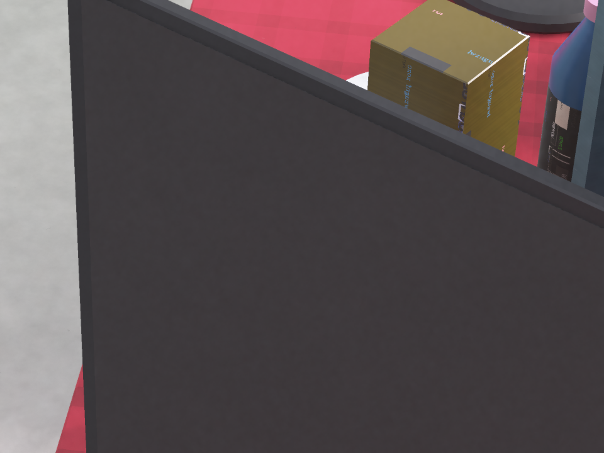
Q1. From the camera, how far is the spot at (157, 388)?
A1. 106.4 centimetres

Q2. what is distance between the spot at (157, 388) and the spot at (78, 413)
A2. 25.9 centimetres

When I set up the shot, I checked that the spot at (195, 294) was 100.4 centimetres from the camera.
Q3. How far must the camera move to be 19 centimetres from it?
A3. 81.4 centimetres

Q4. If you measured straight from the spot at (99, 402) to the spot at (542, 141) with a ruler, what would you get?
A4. 47.1 centimetres

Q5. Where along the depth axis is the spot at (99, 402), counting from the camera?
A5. 110.4 centimetres

